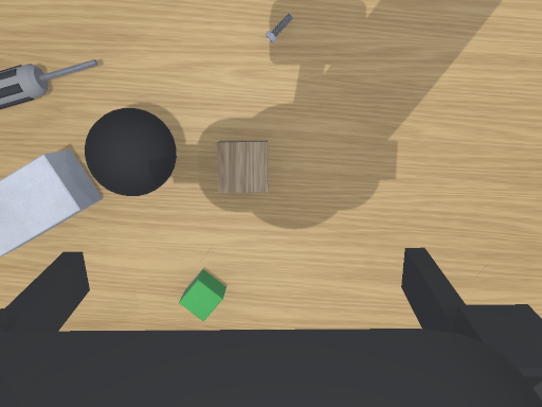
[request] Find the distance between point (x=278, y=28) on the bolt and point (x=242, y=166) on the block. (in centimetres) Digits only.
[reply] 9.4
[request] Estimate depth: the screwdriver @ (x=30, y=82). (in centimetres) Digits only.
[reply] 27.9
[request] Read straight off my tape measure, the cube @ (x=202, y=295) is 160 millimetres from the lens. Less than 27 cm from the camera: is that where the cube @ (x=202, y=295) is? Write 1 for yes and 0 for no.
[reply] 1
